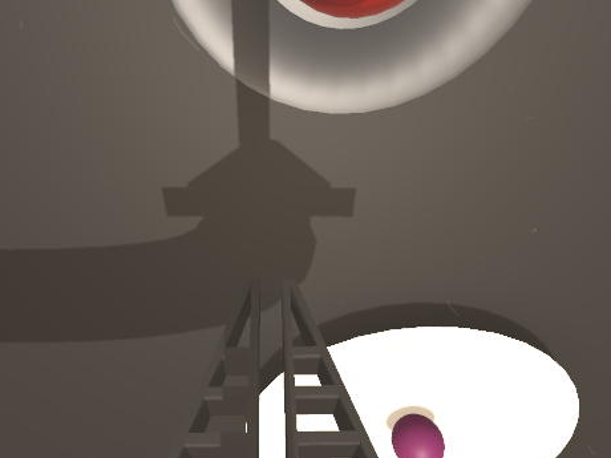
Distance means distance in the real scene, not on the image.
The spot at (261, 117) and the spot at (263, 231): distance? Approx. 0.072m.
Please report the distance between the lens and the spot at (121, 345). Approx. 0.297m.
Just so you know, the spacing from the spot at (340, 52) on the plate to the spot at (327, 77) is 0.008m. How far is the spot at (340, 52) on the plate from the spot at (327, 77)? 0.008m.
